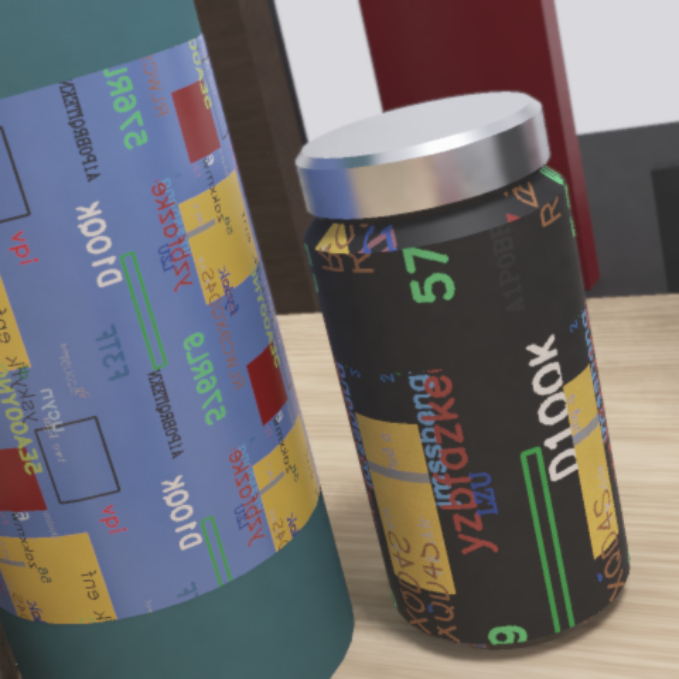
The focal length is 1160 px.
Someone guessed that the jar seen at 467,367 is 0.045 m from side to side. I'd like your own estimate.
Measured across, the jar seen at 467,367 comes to 0.059 m.
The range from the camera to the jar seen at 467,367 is 0.249 m.
